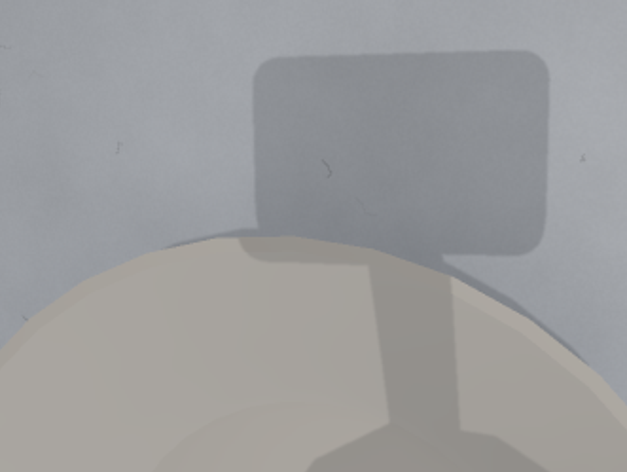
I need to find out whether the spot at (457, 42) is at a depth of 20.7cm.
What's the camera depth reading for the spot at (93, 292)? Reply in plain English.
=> 17.2cm, roughly.
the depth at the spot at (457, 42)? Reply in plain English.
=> Its depth is about 16.6cm.
